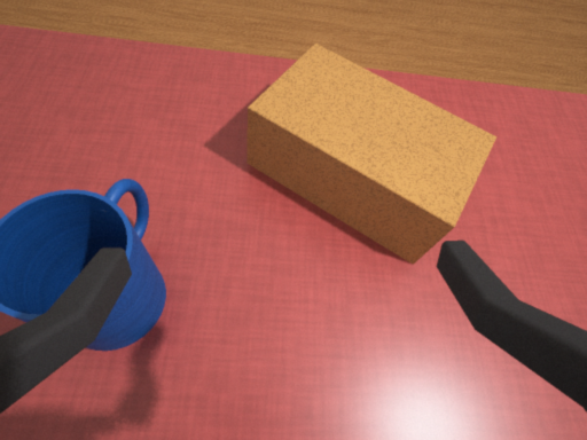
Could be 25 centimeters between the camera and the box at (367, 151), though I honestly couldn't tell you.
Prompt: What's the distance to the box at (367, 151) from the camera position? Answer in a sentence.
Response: The box at (367, 151) sits 31.2 centimeters from the camera.

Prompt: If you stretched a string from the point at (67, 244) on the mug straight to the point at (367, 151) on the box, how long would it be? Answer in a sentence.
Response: A string stretched from the point at (67, 244) on the mug to the point at (367, 151) on the box would measure 25.2 centimeters.

